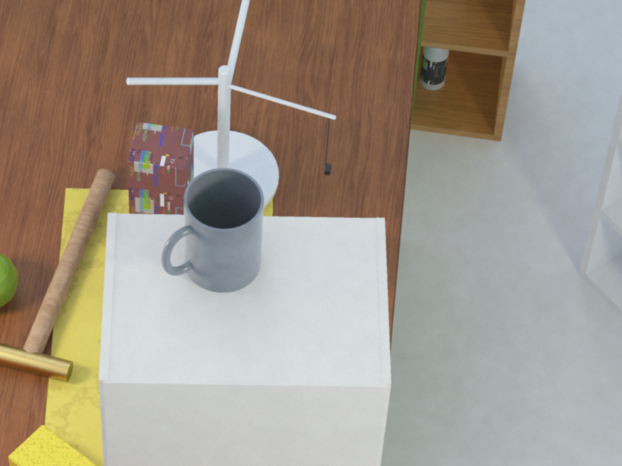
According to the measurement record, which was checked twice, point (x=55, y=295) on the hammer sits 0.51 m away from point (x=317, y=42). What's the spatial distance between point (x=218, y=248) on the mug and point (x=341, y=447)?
~0.24 m

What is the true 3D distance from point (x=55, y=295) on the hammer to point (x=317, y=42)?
0.51 m

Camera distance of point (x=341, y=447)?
~2.2 m

